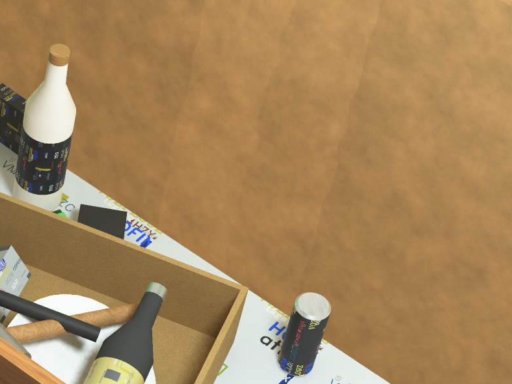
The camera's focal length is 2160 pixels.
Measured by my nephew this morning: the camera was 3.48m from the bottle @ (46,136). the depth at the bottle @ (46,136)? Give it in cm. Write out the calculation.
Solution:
Depth ≈ 348.0 cm (given)
No estimate is needed, so the answer is 348.0 cm.
